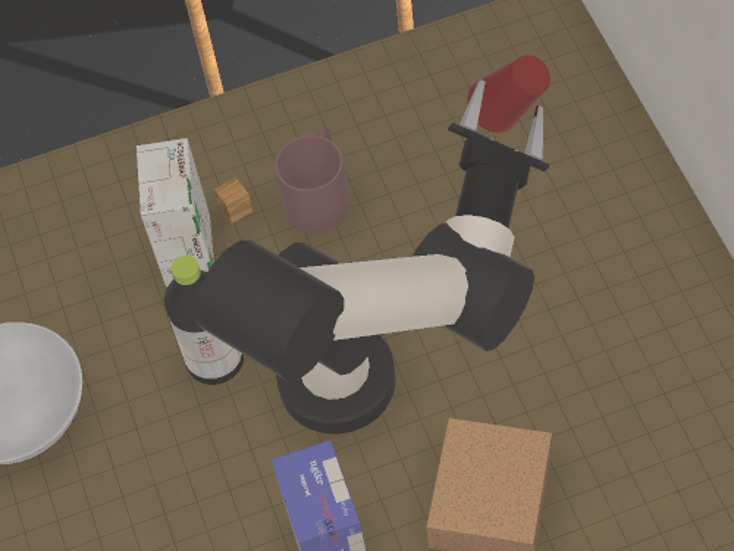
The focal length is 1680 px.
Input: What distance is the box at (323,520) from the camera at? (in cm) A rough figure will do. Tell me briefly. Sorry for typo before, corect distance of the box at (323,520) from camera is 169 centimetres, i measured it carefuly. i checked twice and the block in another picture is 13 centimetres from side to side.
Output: 169 centimetres.
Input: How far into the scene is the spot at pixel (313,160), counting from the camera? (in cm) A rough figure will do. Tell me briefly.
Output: 208 centimetres.
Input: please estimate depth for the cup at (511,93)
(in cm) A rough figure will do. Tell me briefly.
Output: The camera is 194 centimetres from the cup at (511,93).
